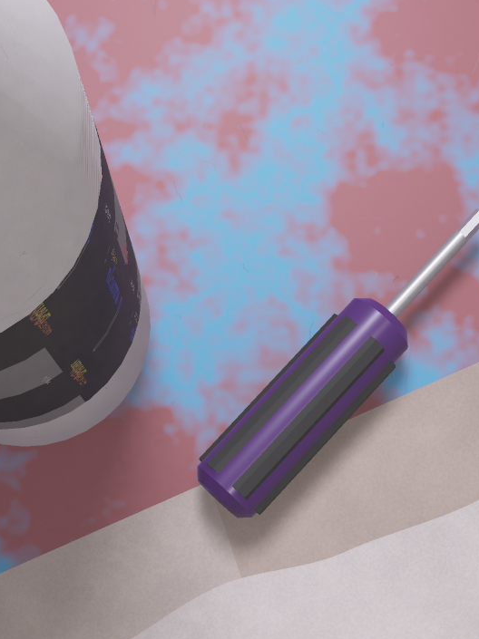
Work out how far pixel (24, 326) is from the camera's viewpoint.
approximately 28.6 cm
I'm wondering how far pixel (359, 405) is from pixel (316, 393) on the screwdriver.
approximately 1.7 cm
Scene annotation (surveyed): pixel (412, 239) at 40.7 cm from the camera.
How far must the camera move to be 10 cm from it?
30.7 cm
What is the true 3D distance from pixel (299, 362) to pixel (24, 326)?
approximately 13.1 cm
